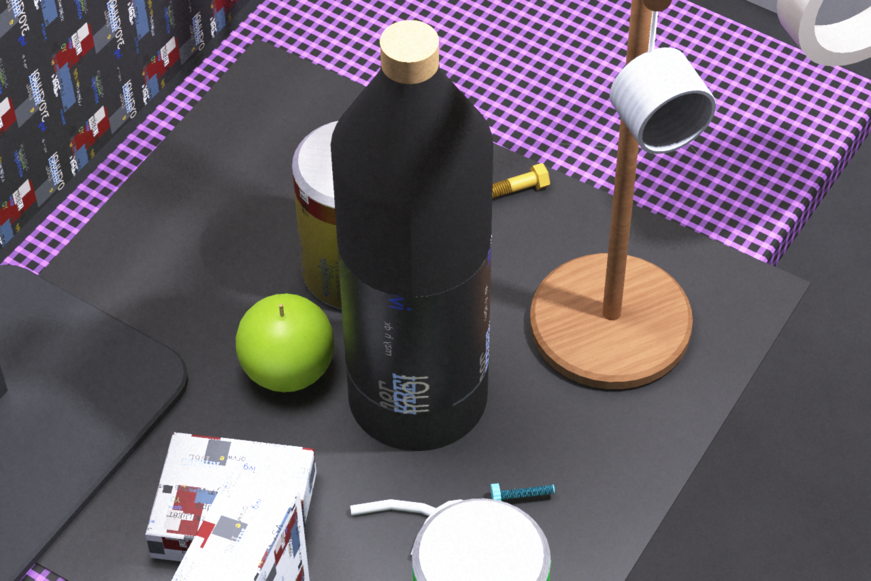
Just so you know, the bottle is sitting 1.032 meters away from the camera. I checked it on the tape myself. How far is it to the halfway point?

0.516 meters.

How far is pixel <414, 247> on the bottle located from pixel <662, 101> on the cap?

About 0.206 meters.

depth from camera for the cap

About 0.866 meters.

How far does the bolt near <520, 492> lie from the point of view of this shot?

About 1.15 meters.

